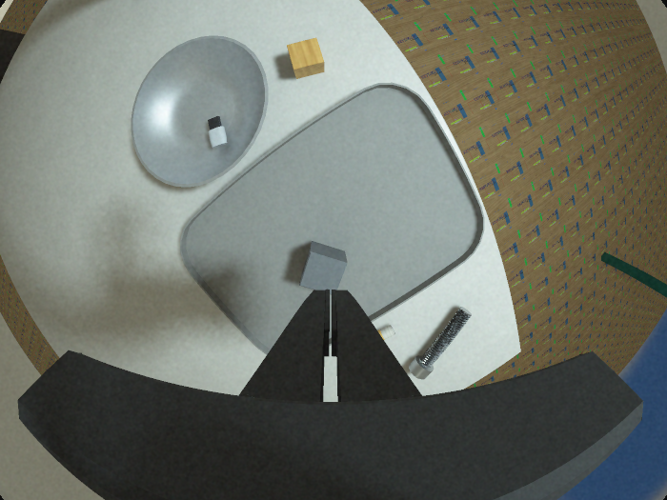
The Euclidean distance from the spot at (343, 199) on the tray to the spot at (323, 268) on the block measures 0.071 meters.
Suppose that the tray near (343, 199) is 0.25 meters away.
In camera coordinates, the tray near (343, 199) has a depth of 0.25 meters.
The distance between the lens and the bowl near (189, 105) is 0.21 meters.
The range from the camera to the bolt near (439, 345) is 0.292 meters.
